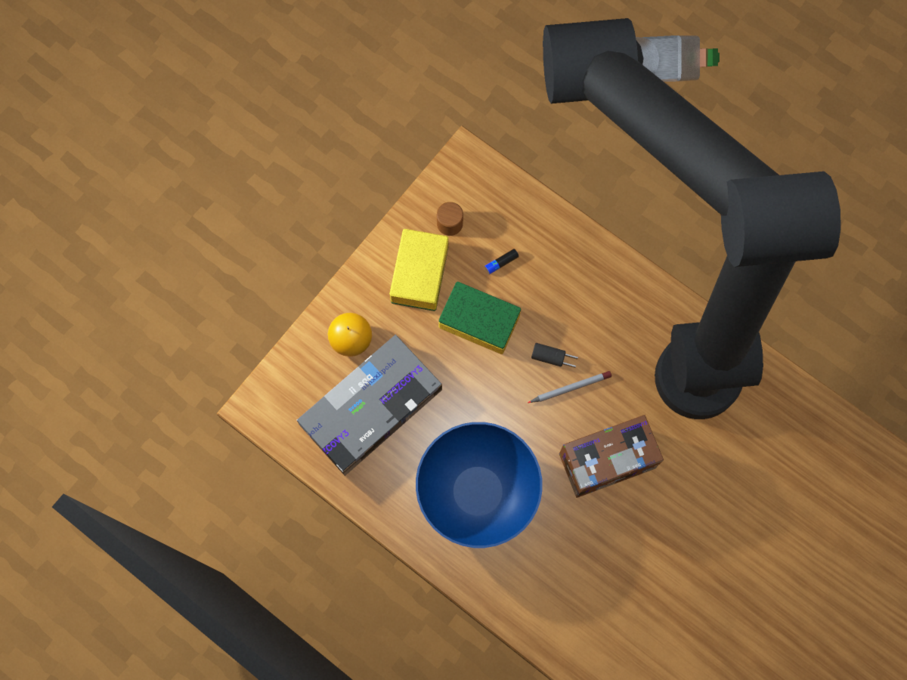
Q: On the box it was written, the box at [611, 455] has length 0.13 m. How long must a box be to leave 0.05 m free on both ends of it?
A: That would be 0.23 m.
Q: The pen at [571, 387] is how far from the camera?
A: It's 1.79 m away.
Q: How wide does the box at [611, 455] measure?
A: 0.07 m
